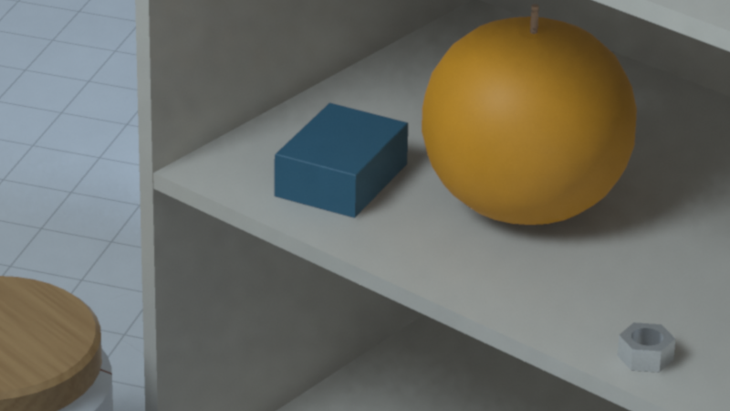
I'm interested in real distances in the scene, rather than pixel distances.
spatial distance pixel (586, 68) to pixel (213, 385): 22.4 centimeters
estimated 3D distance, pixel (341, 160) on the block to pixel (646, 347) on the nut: 14.3 centimeters
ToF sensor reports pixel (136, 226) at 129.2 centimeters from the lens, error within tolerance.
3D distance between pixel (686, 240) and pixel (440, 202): 8.9 centimeters
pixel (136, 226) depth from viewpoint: 129.2 centimeters
